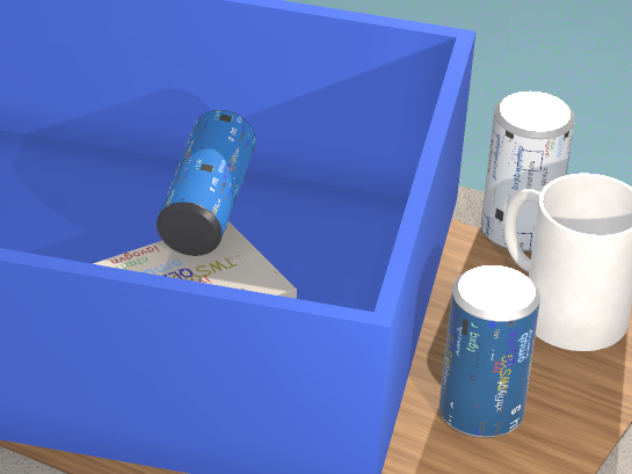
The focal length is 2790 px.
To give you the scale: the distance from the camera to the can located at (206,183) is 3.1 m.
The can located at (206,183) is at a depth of 3.1 m.
